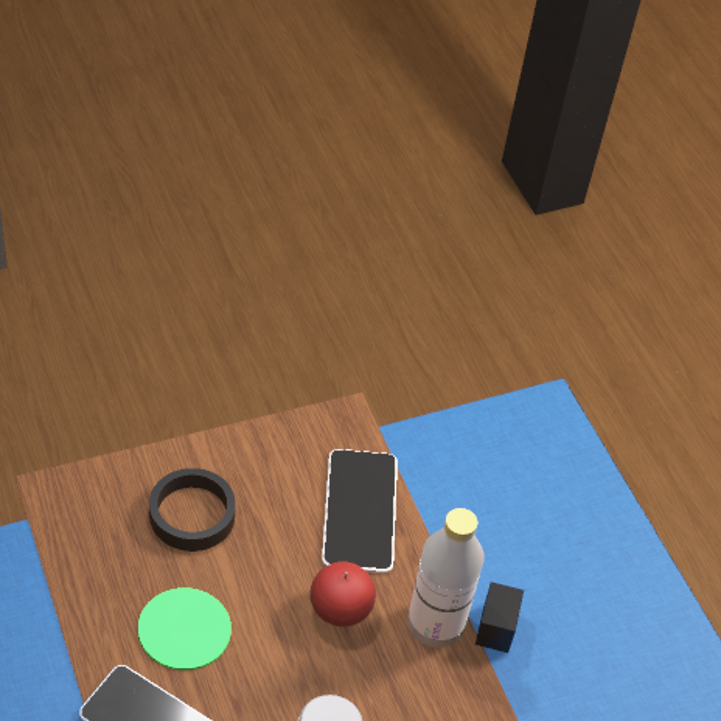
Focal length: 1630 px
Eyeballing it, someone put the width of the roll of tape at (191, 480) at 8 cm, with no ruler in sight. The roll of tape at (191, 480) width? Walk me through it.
Depth ≈ 178.8 cm
Opposite edges: (149, 509), (233, 509)
Apparent size = 233 - 149 = 84 px
True size = depth × apparent size / focal length = 178.8 × 84 / 1630 = 9.2 cm
